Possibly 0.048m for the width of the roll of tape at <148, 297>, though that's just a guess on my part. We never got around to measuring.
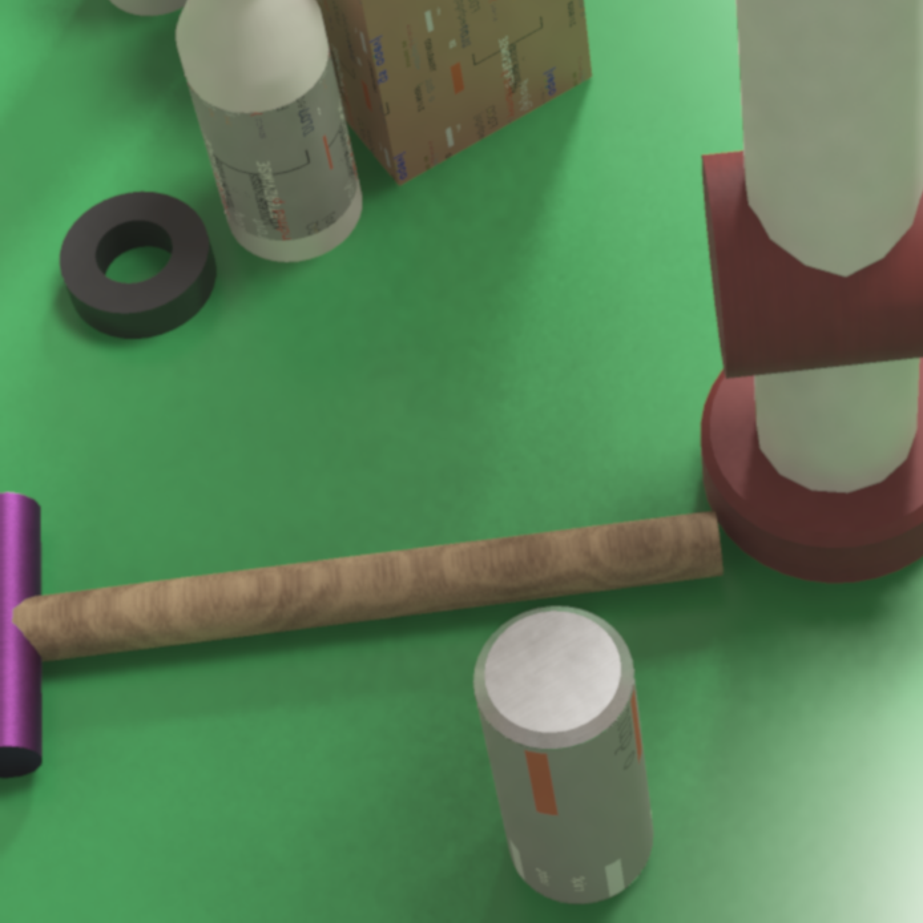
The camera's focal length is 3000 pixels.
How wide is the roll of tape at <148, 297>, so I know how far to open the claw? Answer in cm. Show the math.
Depth ≈ 123.0 cm
Edge pixels: (66, 289), (209, 241)
Size in pixels = √((209 - 66)² + (289 - 241)²) = 151 px
Physical size = depth · size in pixels / focal length = 123.0 · 151 / 3000 = 6.2 cm
